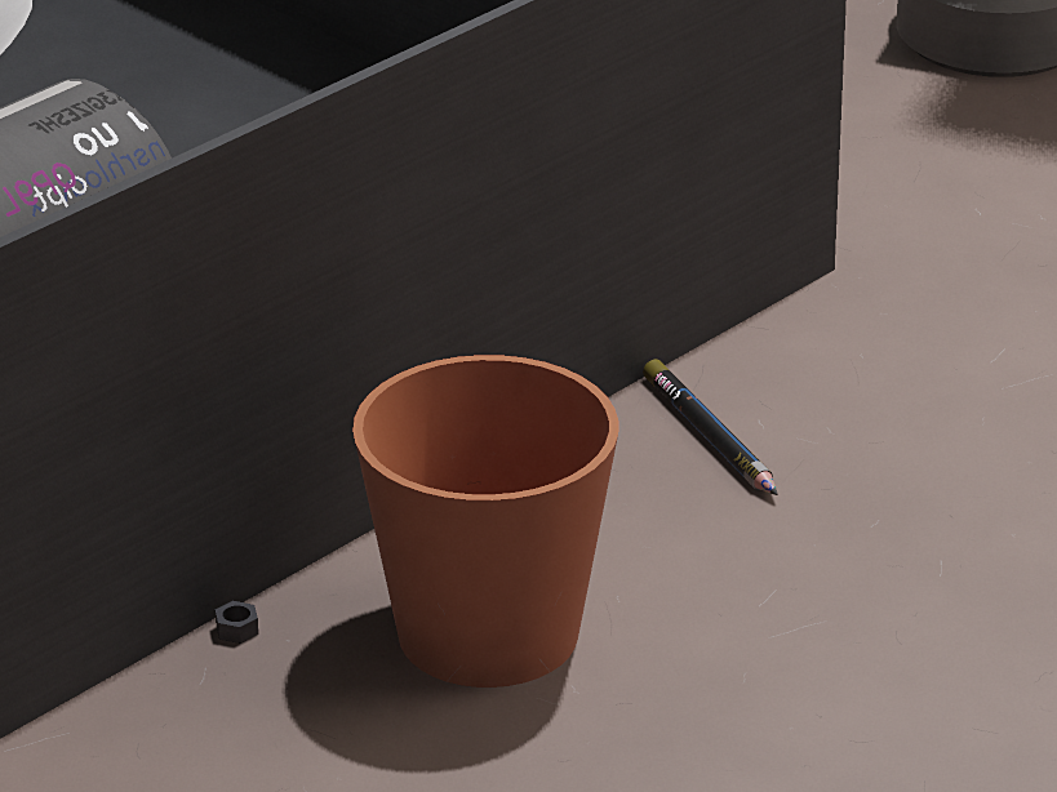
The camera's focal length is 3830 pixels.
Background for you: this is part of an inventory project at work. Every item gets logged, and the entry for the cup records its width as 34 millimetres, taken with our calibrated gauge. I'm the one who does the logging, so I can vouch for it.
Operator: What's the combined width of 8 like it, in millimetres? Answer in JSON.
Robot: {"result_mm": 272}
